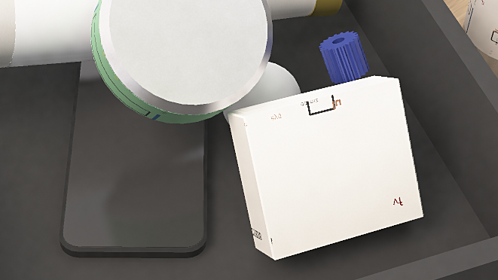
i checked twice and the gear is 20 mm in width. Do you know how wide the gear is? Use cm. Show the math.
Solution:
Physical size = 2.0 cm (given)
So the width is 2.0 cm.
